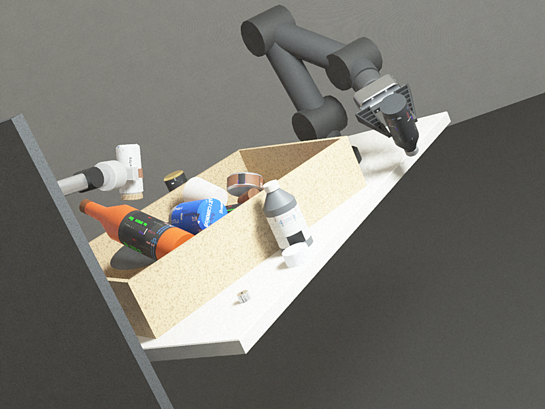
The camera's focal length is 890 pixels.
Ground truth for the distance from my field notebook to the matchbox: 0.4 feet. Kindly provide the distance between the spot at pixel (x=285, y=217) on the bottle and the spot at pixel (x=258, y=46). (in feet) Just about 1.8 feet.
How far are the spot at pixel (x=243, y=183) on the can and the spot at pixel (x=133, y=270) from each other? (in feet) The distance is about 1.1 feet.
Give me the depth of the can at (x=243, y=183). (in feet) Its depth is about 6.5 feet.
